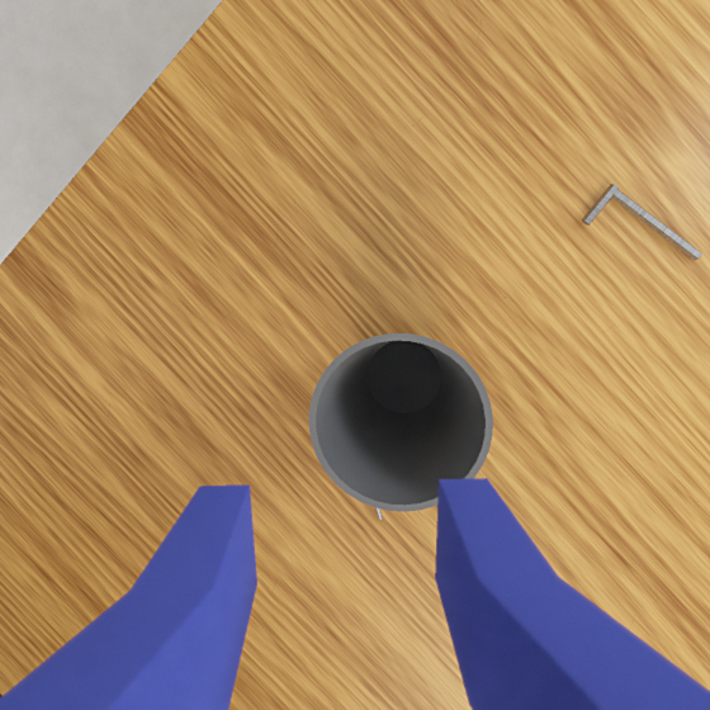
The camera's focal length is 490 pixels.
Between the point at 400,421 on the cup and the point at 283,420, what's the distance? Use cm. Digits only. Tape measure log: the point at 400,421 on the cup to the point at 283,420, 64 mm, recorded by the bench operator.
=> 6.4
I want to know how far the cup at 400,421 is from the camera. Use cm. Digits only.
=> 23.4
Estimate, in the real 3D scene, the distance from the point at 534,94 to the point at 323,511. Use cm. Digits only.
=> 22.9
